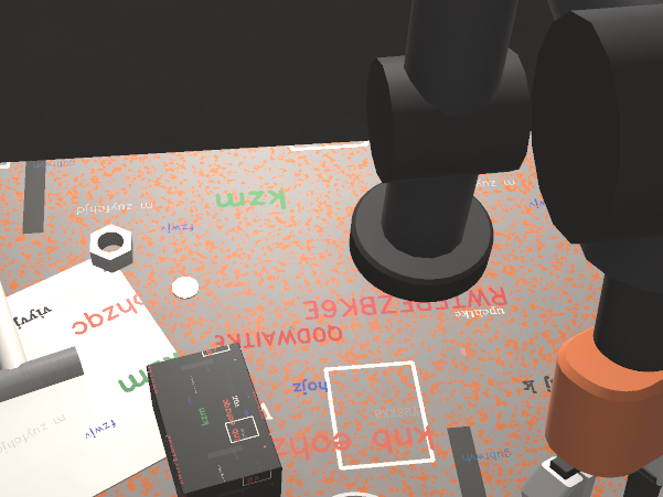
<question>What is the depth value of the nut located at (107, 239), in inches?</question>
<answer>39.9 in.</answer>
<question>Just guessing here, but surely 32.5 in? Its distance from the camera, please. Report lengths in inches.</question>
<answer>39.9 in.</answer>
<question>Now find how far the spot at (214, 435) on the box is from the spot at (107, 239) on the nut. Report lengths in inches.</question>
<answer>10.9 in.</answer>
